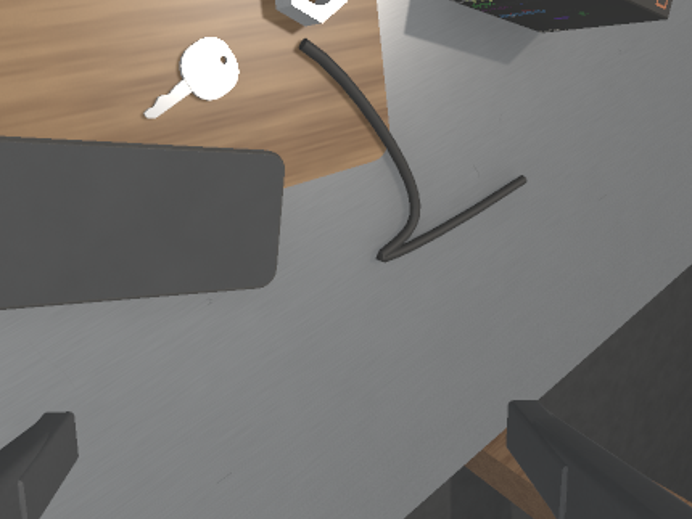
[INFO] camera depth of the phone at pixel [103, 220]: 24 centimetres.
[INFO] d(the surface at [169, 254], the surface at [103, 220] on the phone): 3.6 centimetres.
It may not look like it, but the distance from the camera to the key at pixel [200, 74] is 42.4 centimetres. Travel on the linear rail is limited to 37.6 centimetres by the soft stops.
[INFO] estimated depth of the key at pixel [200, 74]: 42.4 centimetres.
